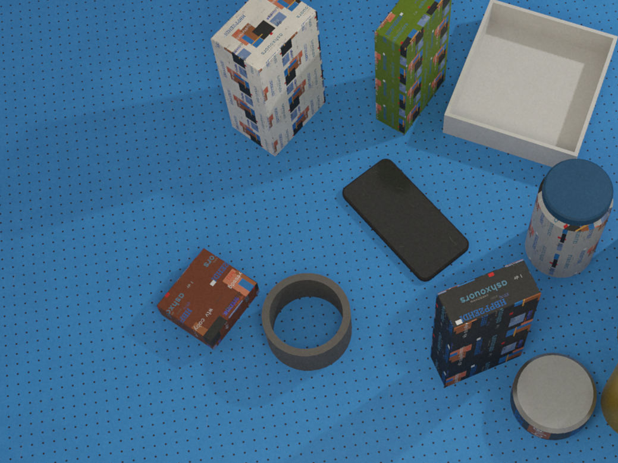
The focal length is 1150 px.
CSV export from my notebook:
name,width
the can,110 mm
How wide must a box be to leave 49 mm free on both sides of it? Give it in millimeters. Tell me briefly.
That would be 208 mm.
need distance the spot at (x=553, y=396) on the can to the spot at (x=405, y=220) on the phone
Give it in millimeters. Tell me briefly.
339 mm
